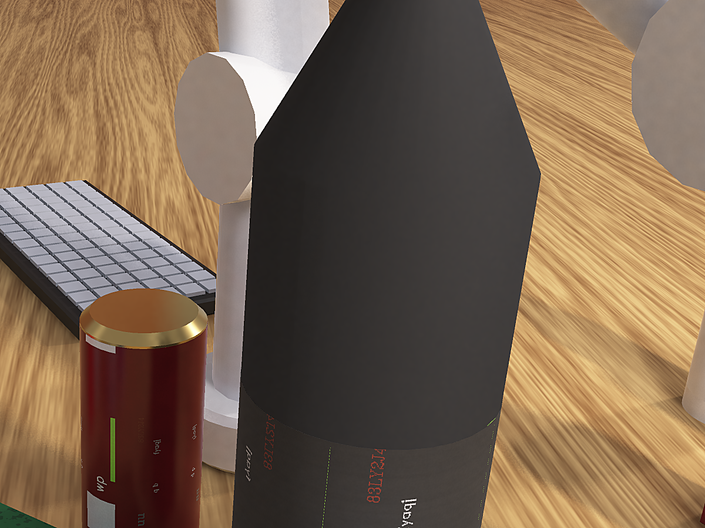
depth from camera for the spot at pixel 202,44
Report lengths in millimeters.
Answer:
Somewhere near 1808 mm.
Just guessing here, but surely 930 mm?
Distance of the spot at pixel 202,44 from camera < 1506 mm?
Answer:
No
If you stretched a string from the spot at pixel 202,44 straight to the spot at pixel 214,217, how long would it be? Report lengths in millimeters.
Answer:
Roughly 972 mm.
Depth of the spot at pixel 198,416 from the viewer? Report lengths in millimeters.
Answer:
Looks like 417 mm.
